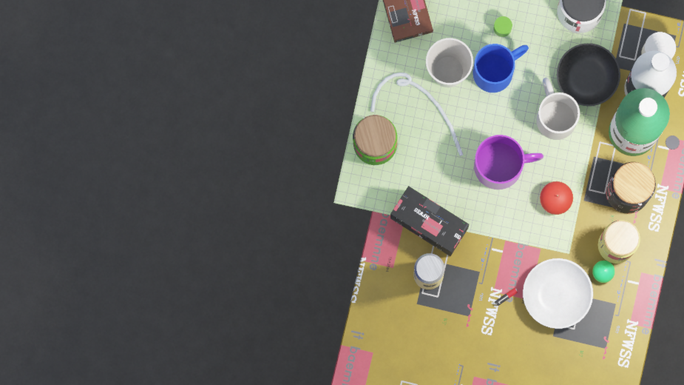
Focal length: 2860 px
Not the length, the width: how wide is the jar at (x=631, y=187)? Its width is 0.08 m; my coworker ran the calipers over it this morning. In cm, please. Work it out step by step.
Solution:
Physical size ≈ 8.0 cm, as given
No estimate is needed, so the answer is 8.0 cm.
